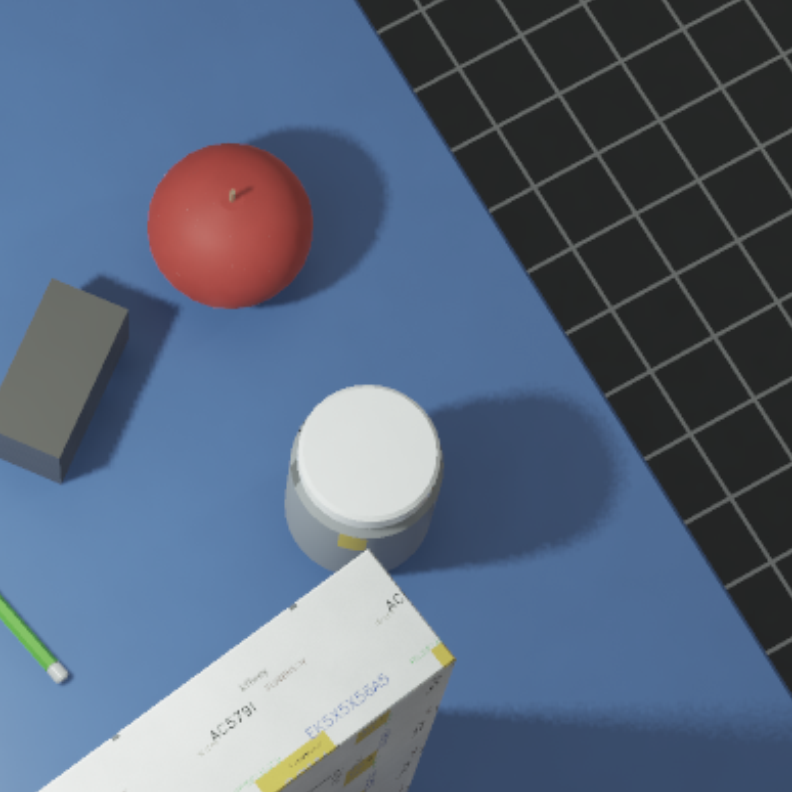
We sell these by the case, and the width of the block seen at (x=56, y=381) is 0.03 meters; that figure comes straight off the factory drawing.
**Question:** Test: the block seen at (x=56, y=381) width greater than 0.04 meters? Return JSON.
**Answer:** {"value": false}

